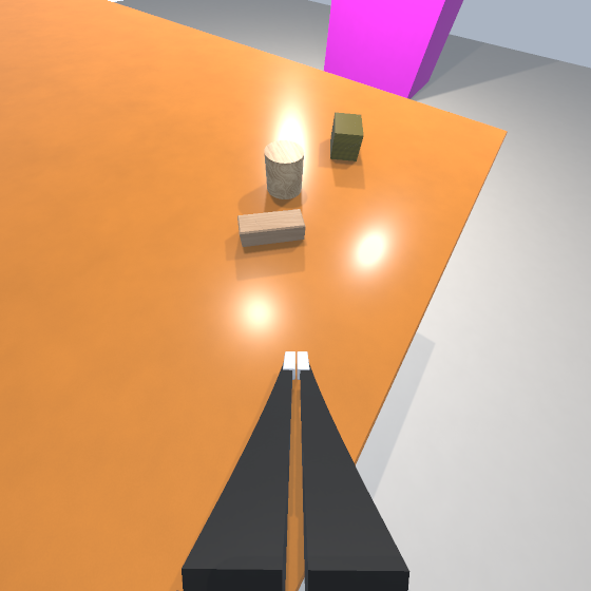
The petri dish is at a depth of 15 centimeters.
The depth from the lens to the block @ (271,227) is 20 centimeters.
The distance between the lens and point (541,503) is 63 centimeters.
